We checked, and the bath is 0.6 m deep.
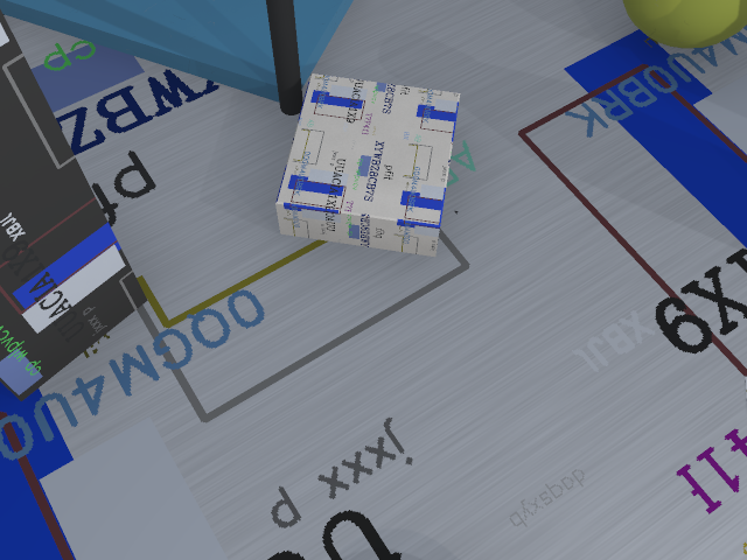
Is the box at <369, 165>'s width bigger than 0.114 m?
No

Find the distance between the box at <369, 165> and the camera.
0.385 m

